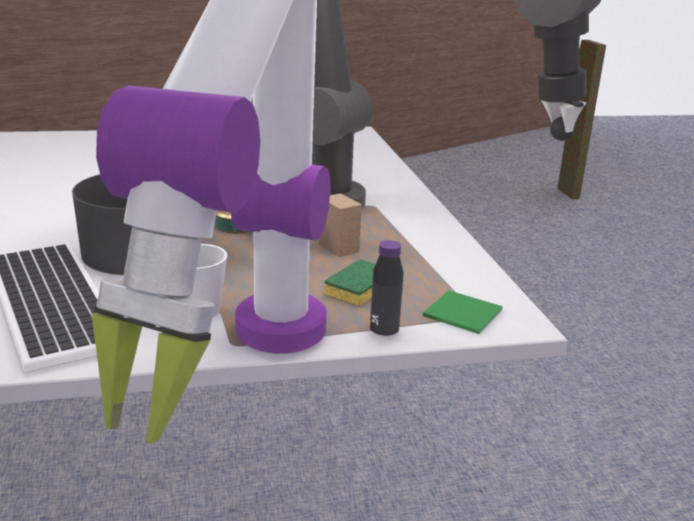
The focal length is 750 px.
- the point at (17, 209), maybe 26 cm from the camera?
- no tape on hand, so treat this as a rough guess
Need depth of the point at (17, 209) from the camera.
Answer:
143.8 cm.
